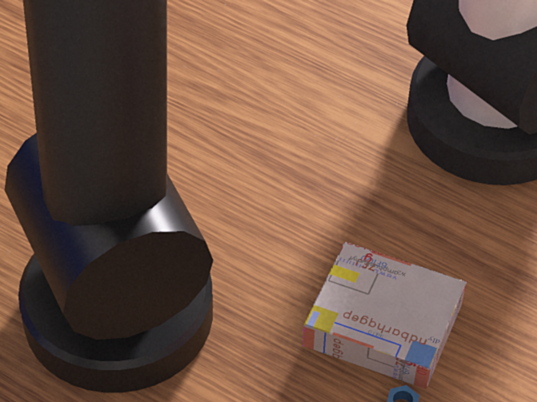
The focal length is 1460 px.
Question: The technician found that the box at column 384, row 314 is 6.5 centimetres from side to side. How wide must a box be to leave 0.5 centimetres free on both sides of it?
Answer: 7.5 centimetres

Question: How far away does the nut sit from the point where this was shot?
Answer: 68.7 centimetres

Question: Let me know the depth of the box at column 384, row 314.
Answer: 69.5 centimetres

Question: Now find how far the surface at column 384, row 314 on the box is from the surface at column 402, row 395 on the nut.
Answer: 4 centimetres

